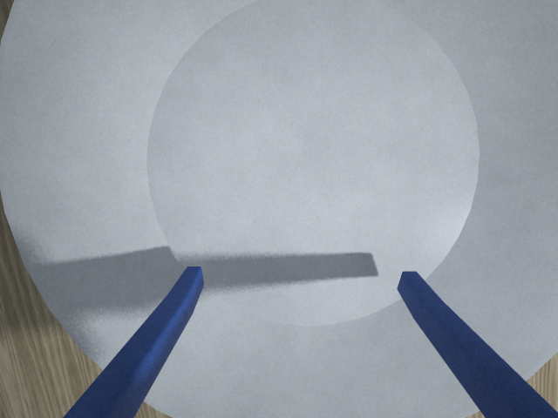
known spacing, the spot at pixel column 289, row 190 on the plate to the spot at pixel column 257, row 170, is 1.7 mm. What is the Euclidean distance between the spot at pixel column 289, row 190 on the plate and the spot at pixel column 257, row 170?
About 1.7 cm, going by the photo. Is 1.7 mm a typo?
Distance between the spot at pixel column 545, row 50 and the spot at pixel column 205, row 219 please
15.3 cm
